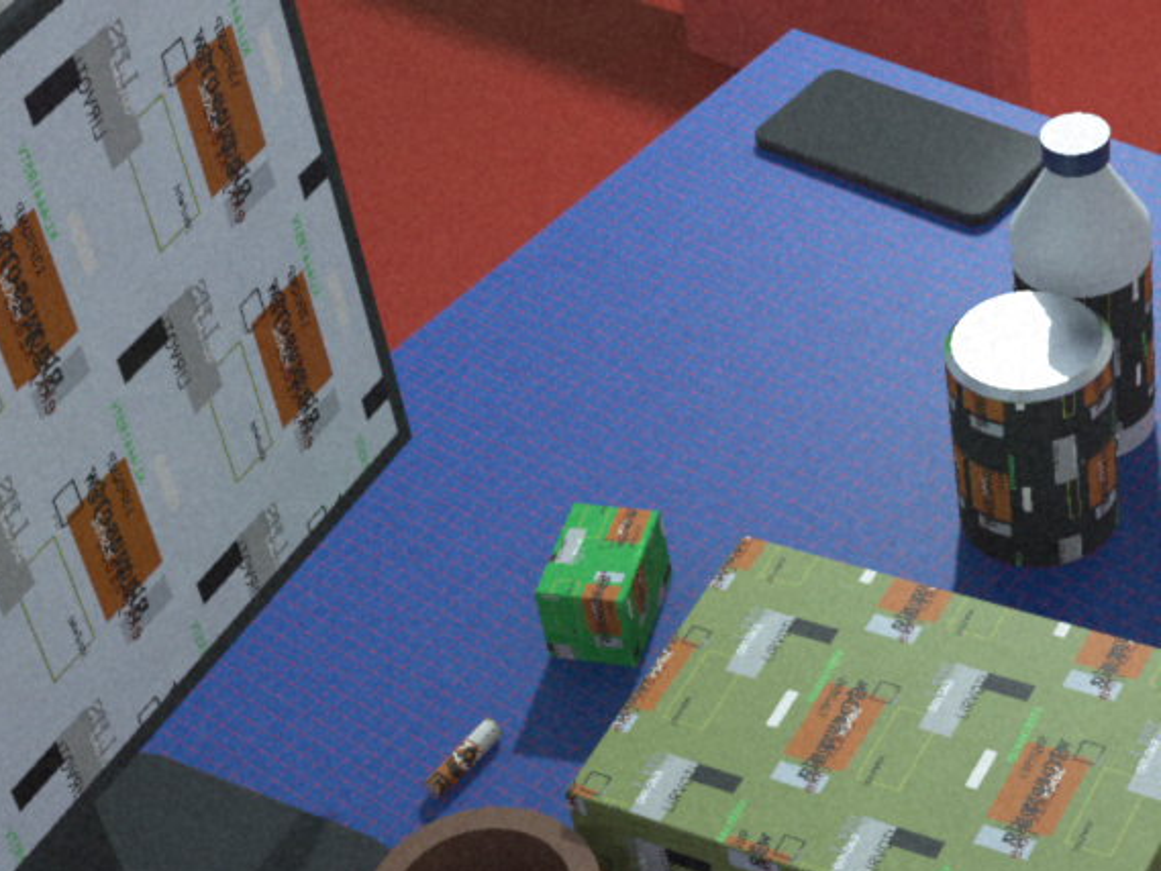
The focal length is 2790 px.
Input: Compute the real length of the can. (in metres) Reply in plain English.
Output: The true length of the can, not its pixel size, is 0.13 m.
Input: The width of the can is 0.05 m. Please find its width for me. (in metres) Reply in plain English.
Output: The can has a width of 0.05 m.
